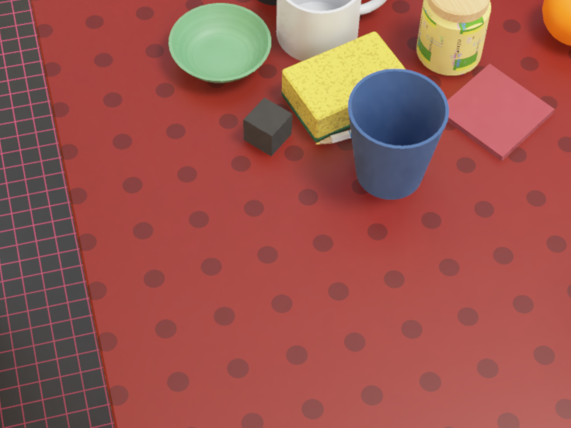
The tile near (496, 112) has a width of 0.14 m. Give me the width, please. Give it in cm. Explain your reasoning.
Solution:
Real size ≈ 14.0 cm (given)
No estimate is needed, so the answer is 14.0 cm.
